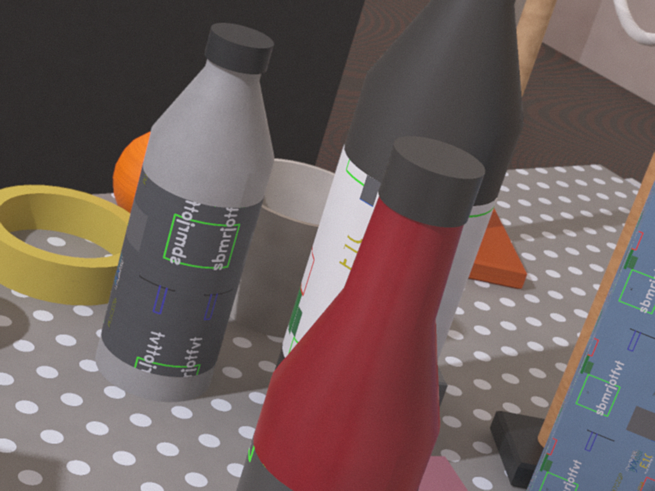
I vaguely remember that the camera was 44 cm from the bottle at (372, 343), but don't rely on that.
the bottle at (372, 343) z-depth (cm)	45
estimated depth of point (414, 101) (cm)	62
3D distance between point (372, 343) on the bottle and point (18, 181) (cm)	91
